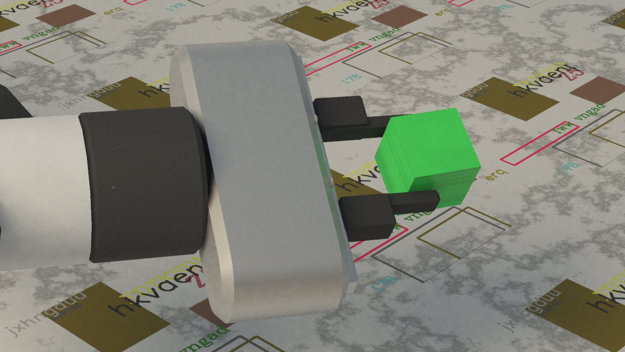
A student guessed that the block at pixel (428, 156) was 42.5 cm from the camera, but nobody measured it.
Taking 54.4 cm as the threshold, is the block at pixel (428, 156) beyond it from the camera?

Yes

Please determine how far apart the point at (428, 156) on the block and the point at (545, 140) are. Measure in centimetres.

About 36.4 cm

